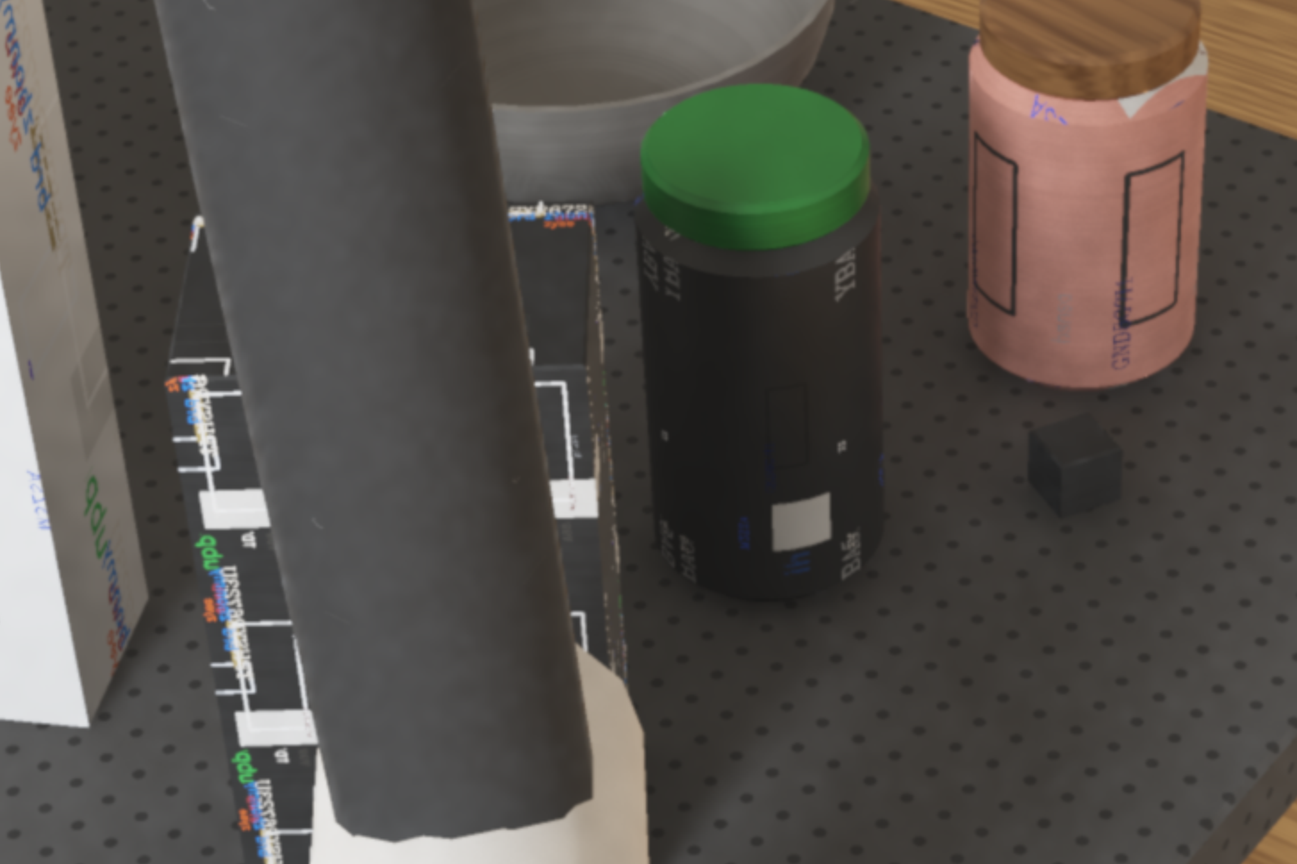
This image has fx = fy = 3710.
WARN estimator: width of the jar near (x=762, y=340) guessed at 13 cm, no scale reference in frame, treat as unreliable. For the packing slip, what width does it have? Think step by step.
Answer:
Depth ≈ 99.4 cm
Opposite edges: (642, 350), (881, 335)
Size in the image = √((881 − 642)² + (350 − 335)²) = 239 px
Physical size = depth × size in the image ÷ focal length = 99.4 × 239 ÷ 3710 = 6.4 cm
